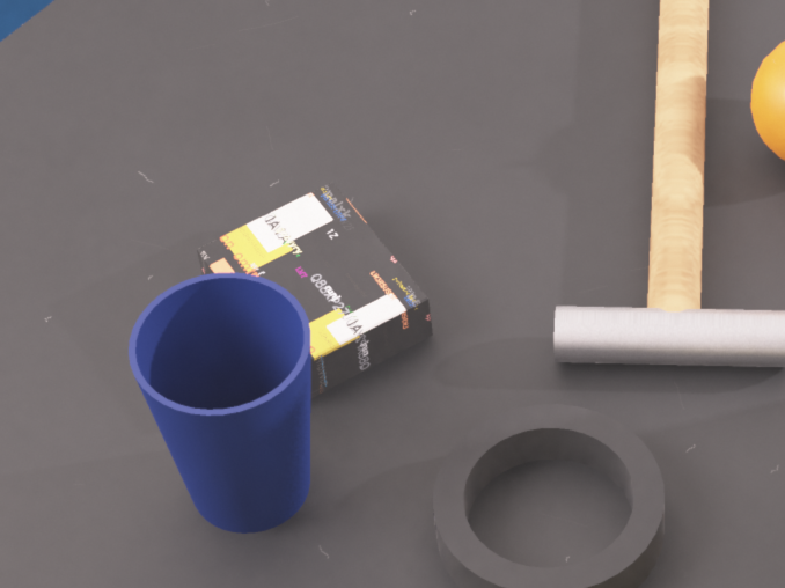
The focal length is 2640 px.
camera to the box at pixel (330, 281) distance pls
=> 1243 mm, roughly.
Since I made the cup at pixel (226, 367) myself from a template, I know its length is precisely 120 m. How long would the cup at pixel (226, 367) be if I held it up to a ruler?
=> 120 m can't be right. It looks like about 119 mm.
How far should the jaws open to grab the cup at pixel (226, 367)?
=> 70 mm, roughly.
